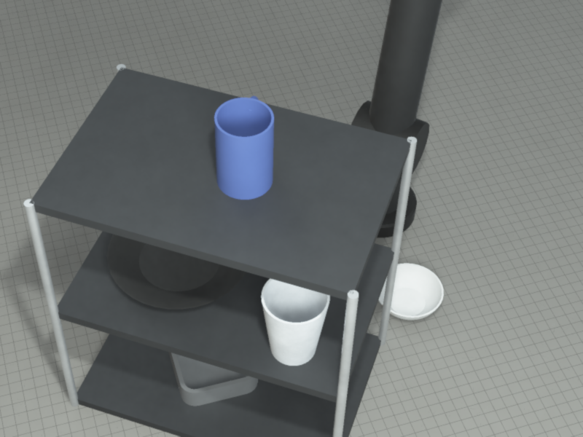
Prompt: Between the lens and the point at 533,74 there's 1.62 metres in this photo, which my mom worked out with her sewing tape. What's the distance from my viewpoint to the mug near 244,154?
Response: about 0.95 metres

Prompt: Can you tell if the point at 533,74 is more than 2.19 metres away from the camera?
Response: no

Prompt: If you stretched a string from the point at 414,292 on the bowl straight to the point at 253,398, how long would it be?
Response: about 0.25 metres

